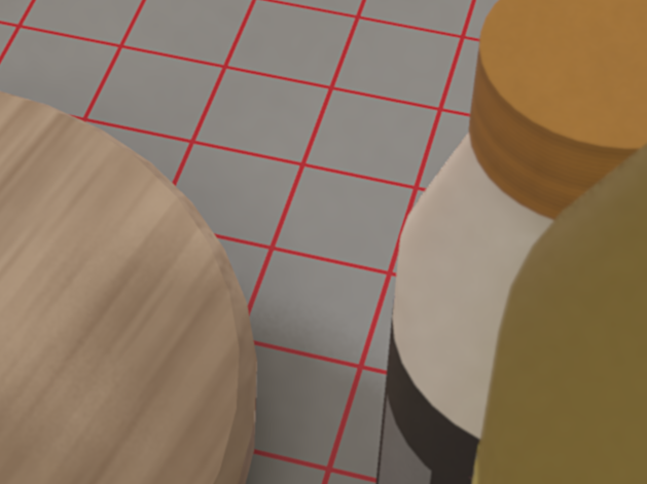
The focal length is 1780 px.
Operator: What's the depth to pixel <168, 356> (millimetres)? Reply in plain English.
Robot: The camera is separated from pixel <168, 356> by 300 mm.
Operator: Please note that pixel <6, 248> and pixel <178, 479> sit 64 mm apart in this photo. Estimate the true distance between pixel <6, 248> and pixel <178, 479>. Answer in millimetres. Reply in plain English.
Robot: The Euclidean distance from pixel <6, 248> to pixel <178, 479> measures 64 mm.
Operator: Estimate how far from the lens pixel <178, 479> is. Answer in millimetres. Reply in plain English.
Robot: Pixel <178, 479> has a depth from the camera of 310 mm.
